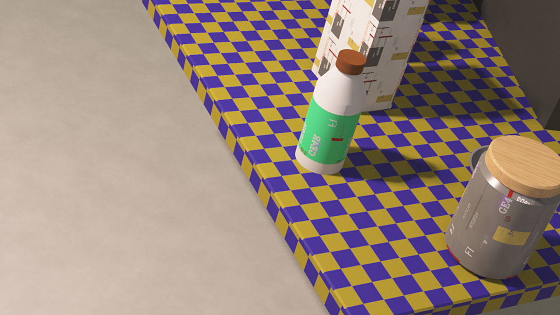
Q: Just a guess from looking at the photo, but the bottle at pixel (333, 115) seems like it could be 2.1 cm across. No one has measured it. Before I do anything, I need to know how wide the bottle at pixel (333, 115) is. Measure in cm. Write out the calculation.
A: Depth ~ 100.0 cm
Edge pixels: (310, 103), (358, 119)
Apparent span = sqrt((358 - 310)**2 + (119 - 103)**2) = 51 px
Focal length ~ 930 px
Actual span = depth * apparent span / focal length = 100.0 * 51 / 930 = 5.5 cm
